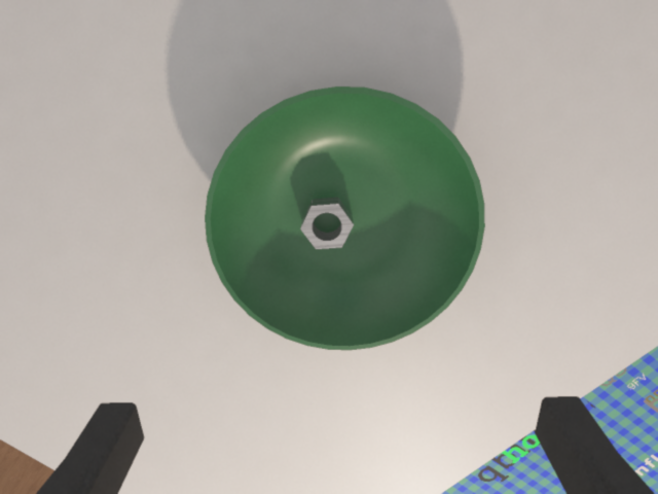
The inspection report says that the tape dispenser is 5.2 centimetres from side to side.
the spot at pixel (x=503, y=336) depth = 29.6 centimetres
